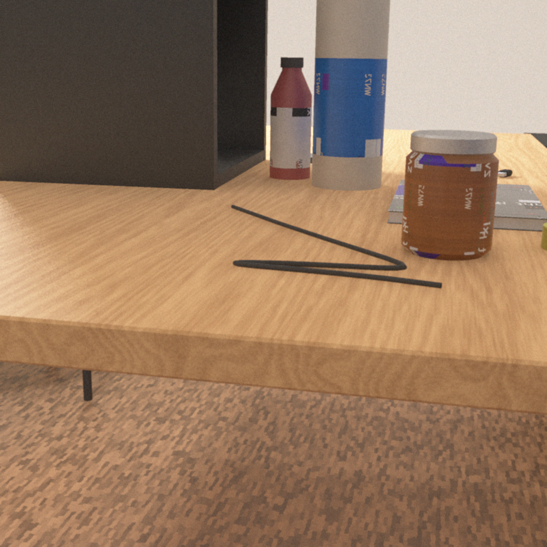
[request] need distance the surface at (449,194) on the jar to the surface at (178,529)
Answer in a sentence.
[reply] I get 1.47 m.
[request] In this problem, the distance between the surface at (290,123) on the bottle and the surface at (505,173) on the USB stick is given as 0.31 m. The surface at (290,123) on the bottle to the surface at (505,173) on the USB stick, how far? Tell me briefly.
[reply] 0.31 m
